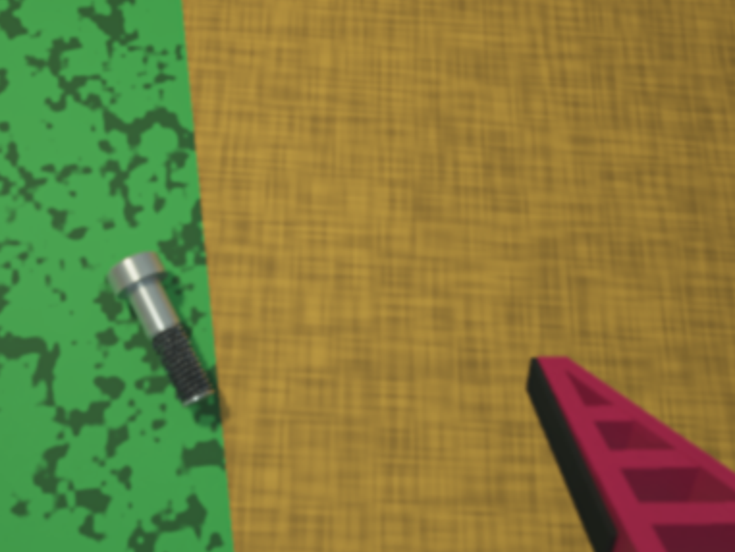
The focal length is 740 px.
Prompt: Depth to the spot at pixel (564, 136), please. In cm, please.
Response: 24.2 cm

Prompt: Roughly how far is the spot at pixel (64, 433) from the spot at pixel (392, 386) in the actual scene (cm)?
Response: 9.1 cm

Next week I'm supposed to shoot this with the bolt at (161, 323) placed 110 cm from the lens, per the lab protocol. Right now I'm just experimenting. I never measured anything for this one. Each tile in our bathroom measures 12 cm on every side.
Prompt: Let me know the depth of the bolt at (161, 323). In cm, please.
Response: 19.2 cm

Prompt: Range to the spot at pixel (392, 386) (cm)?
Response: 21.2 cm

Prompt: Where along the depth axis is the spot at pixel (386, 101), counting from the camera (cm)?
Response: 23.5 cm

